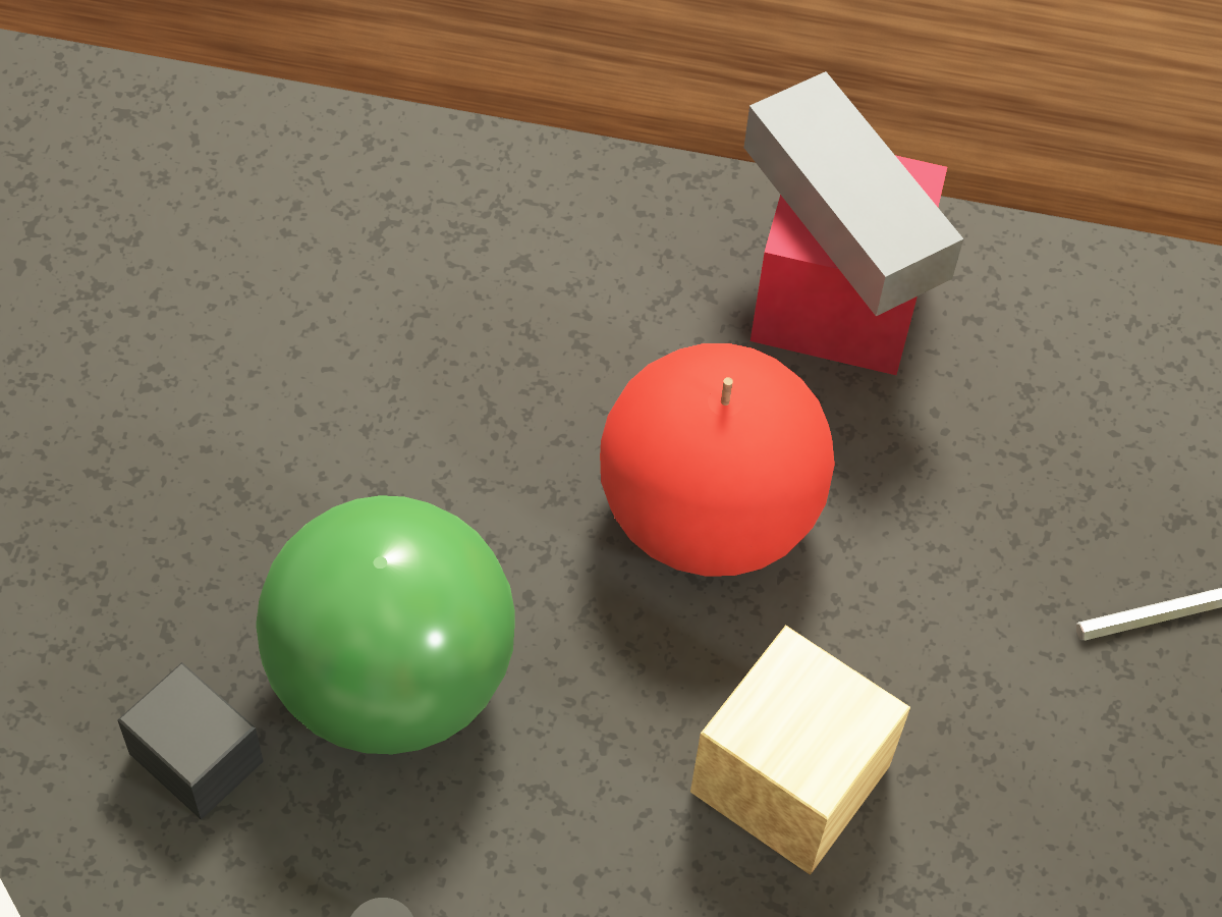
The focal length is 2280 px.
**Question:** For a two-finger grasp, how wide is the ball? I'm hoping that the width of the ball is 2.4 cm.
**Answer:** 6.6 cm

